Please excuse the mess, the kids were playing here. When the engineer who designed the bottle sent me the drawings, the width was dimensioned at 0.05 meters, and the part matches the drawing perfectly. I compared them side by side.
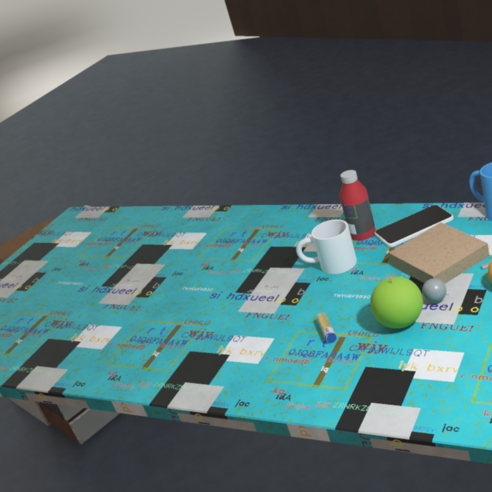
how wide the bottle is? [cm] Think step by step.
Actual size ≈ 5.0 cm (from the question)
Answer: 5.0 cm
